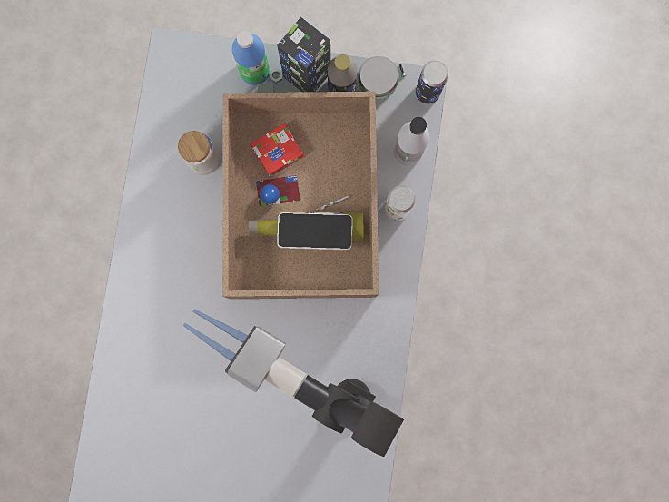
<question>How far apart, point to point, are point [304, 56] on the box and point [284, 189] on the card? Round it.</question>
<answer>0.3 meters</answer>
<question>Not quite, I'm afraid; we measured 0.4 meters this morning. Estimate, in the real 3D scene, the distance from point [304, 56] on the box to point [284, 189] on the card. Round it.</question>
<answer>0.4 meters</answer>
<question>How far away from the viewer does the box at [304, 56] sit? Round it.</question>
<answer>2.2 meters</answer>
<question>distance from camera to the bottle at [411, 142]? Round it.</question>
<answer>2.2 meters</answer>
